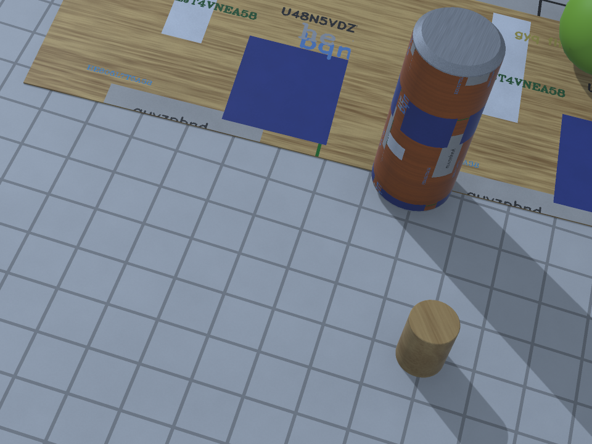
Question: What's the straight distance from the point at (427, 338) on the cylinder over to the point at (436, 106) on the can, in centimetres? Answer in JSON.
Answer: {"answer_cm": 13}

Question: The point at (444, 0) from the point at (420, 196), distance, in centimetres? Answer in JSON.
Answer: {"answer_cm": 20.4}

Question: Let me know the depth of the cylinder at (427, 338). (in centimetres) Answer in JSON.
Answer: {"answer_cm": 66.3}

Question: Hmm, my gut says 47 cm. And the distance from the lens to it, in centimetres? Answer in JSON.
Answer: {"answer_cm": 66.3}

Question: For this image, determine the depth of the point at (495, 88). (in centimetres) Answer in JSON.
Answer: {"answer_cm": 83.5}

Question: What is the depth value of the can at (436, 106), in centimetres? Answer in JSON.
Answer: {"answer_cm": 67.8}

